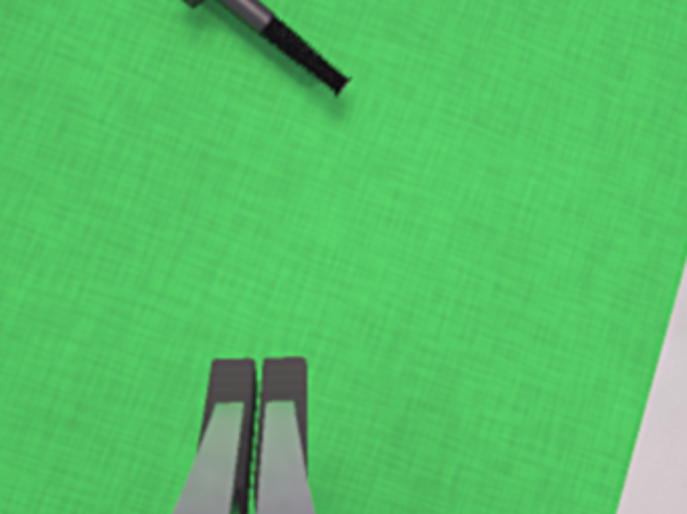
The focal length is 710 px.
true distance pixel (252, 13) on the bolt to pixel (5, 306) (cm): 10
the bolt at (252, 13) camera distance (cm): 18
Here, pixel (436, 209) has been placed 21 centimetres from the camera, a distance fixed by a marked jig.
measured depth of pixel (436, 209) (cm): 21
